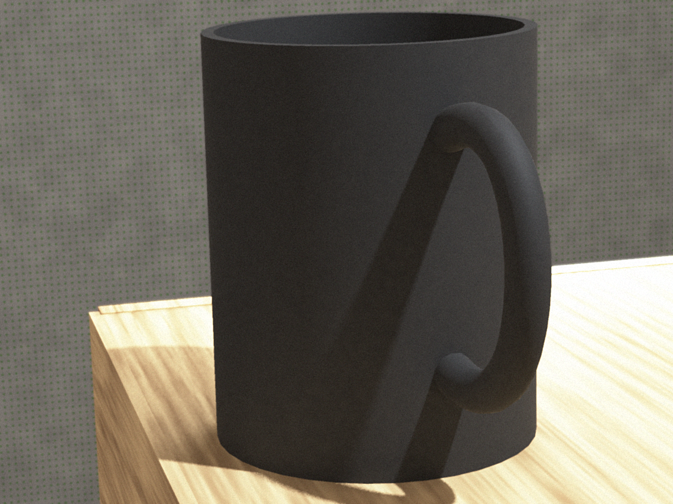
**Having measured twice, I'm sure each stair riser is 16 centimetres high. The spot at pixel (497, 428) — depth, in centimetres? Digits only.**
40.3

